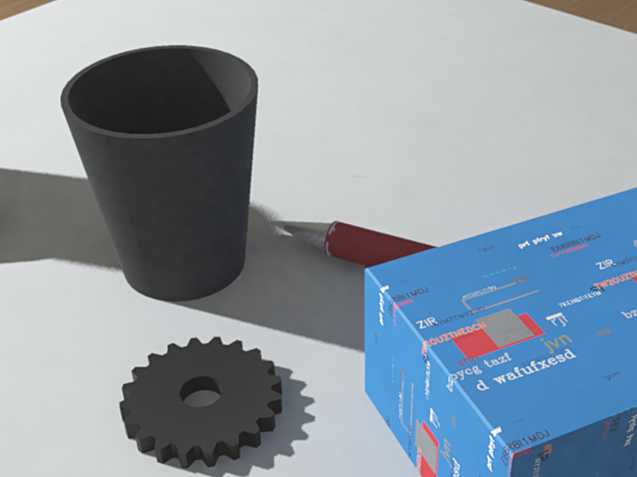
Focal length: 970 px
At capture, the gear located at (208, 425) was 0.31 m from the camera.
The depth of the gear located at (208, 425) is 0.31 m.
